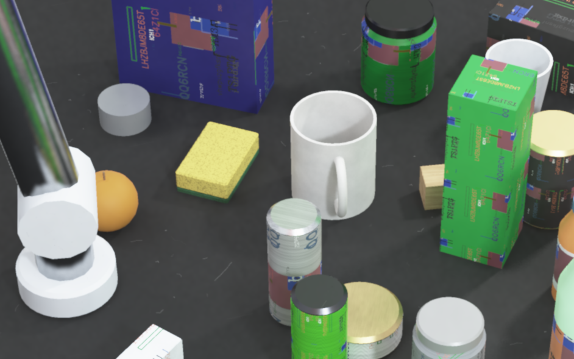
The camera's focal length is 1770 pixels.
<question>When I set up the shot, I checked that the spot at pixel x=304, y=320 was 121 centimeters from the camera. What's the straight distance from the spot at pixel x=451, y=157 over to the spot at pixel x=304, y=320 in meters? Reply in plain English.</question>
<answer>The 3D distance between the spot at pixel x=451, y=157 and the spot at pixel x=304, y=320 comes to 0.19 m.</answer>
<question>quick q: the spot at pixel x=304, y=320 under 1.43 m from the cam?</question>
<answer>yep</answer>
